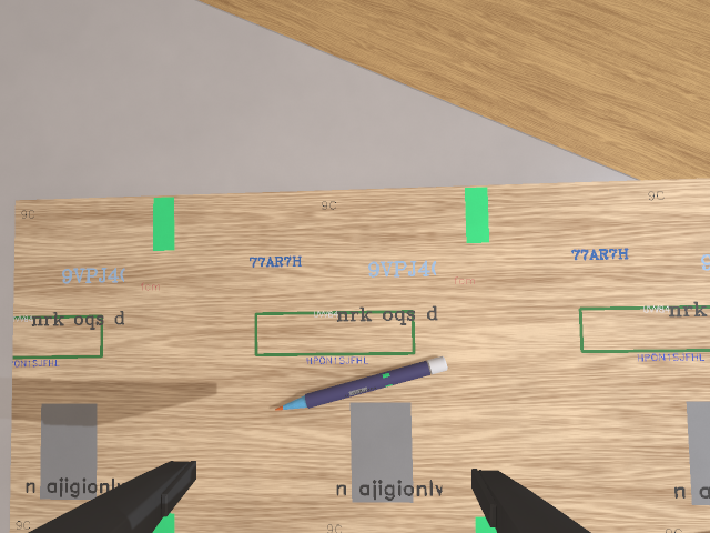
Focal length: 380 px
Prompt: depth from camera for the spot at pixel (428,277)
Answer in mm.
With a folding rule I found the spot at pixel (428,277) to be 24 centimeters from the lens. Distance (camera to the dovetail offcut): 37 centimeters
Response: 240 millimetres

